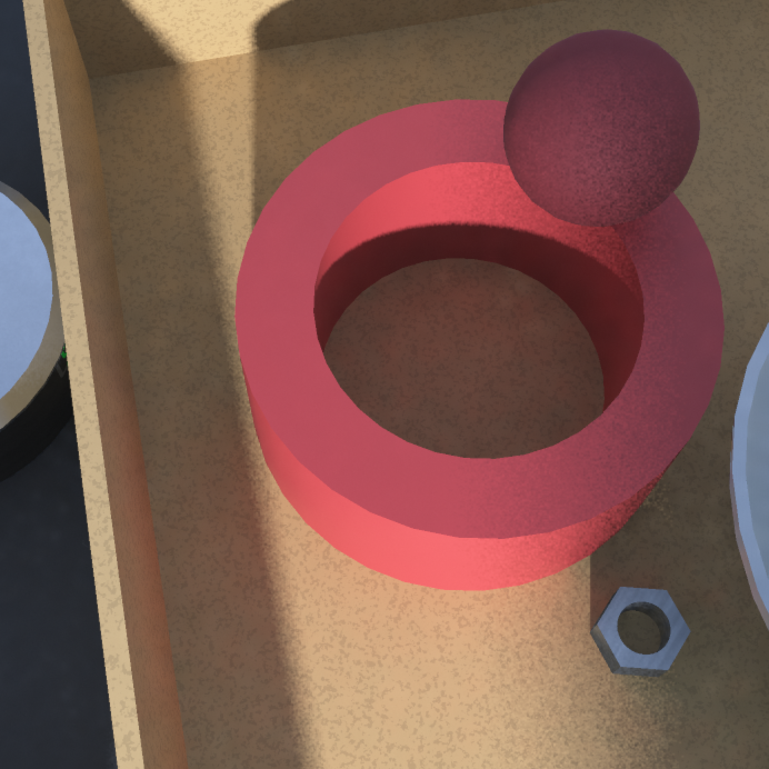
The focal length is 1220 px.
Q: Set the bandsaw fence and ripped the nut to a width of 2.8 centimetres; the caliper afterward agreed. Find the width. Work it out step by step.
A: True span = 2.8 cm, as given
No estimate is needed, so the answer is 2.8 cm.
